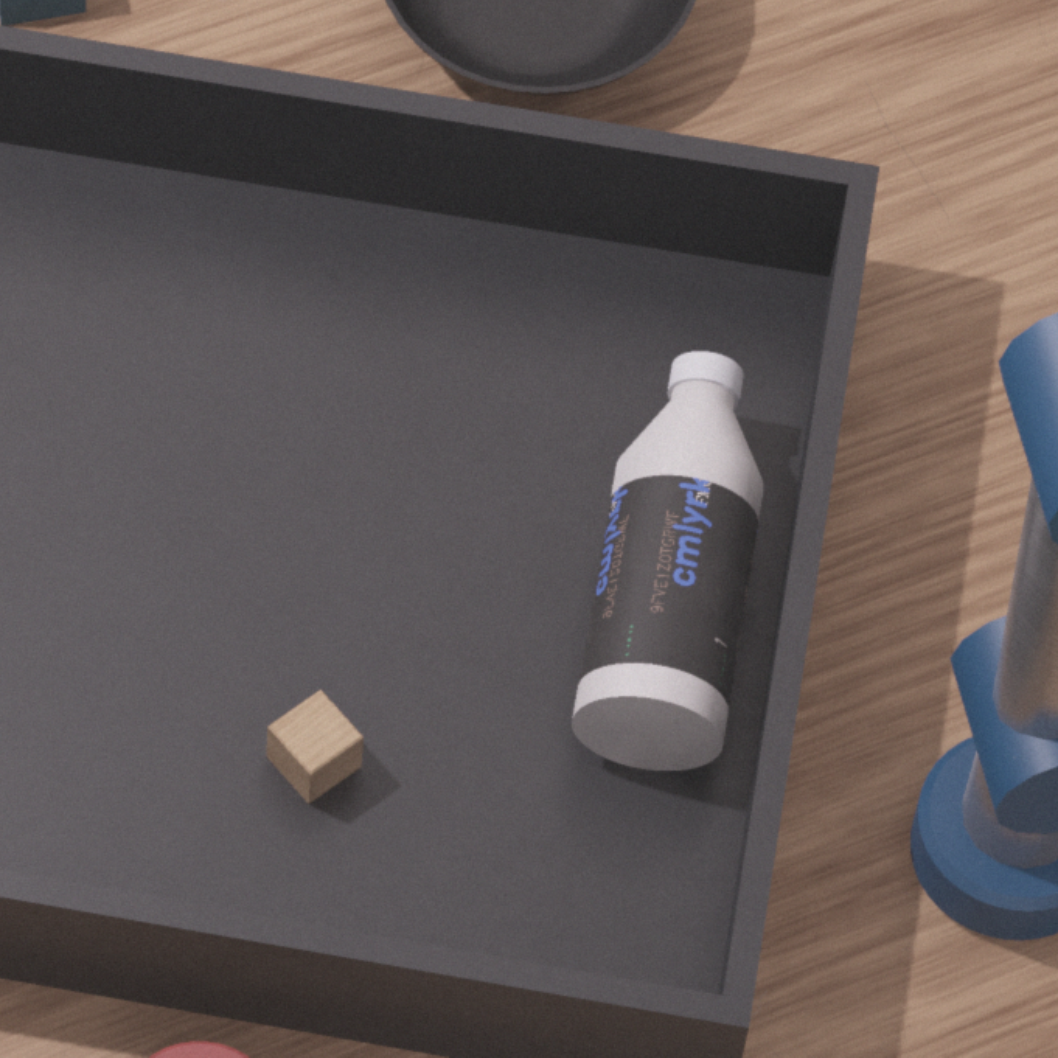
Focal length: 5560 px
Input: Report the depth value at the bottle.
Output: around 2.23 m
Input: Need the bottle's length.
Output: around 0.18 m
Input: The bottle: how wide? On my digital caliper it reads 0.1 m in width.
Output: 0.1 m
